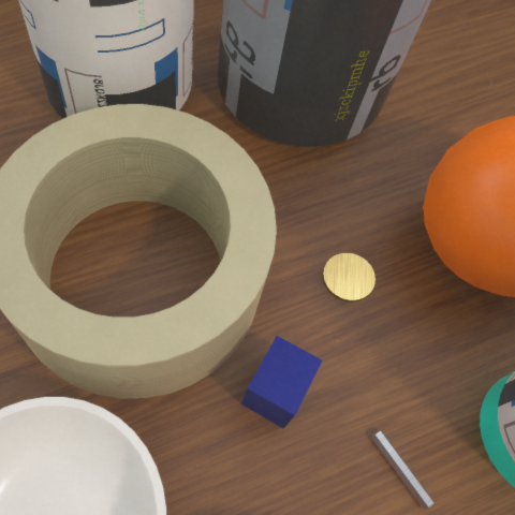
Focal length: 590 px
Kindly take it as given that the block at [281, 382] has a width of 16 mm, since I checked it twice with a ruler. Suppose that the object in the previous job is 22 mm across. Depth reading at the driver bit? The driver bit has a depth from the camera of 191 mm.
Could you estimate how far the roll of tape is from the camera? Relative to the camera, the roll of tape sits at a depth of 220 mm.
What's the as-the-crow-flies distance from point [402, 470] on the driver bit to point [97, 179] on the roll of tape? Going straight from point [402, 470] on the driver bit to point [97, 179] on the roll of tape covers 145 mm.
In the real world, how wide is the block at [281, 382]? Measured across, the block at [281, 382] comes to 16 mm.
